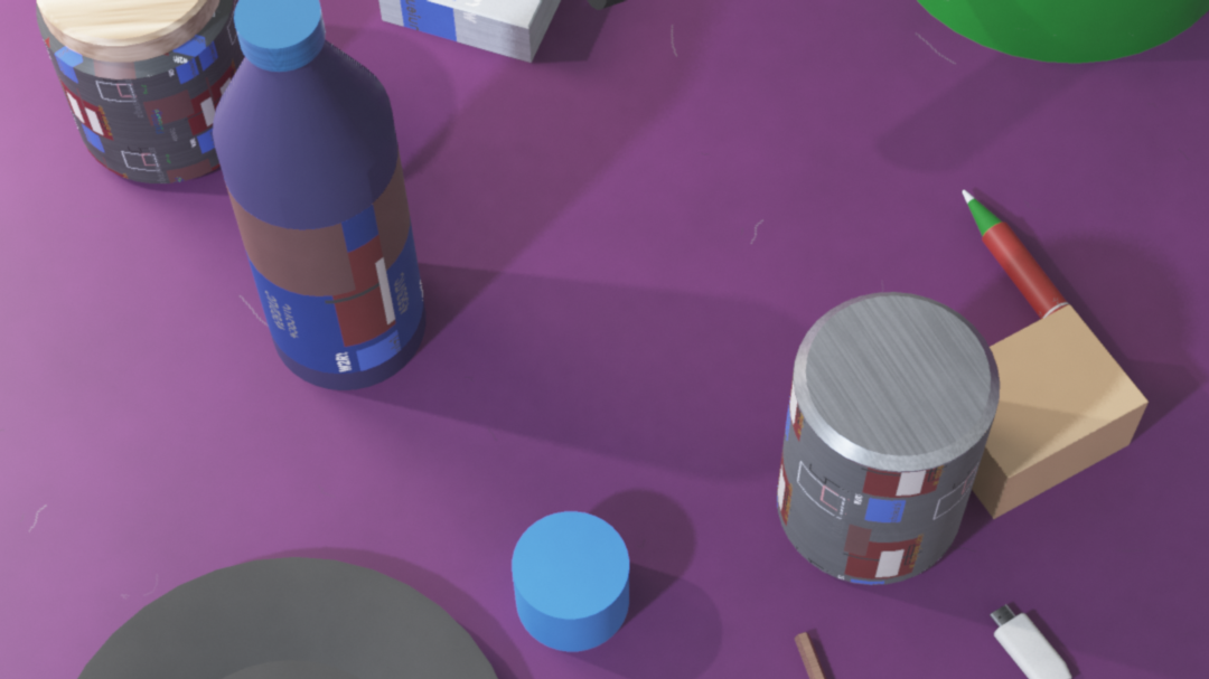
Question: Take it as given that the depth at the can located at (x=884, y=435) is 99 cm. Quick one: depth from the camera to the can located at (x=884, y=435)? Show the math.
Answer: Depth ~ 99.0 cm, as given
So the depth is 99.0 cm.
